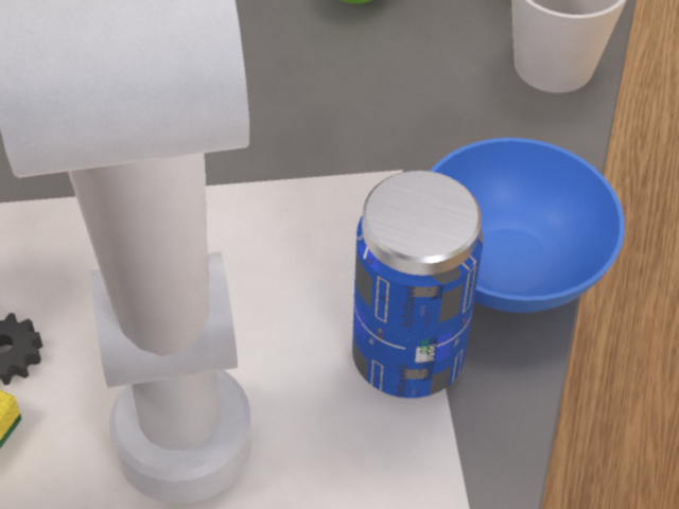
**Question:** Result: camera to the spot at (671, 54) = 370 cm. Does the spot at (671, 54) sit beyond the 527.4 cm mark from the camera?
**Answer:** No

